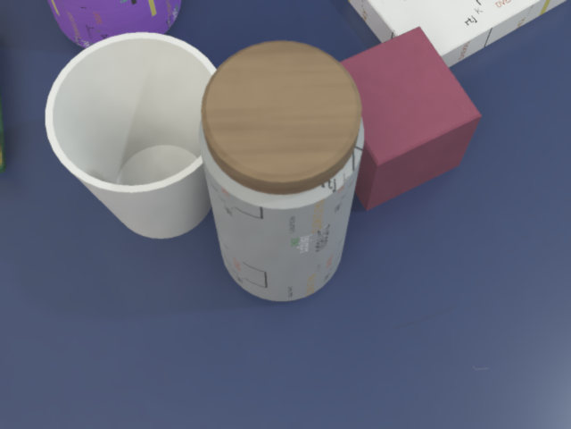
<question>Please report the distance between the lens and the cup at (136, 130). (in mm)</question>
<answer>Around 427 mm.</answer>
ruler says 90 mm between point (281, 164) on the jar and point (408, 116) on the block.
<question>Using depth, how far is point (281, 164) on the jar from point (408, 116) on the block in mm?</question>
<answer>90 mm.</answer>
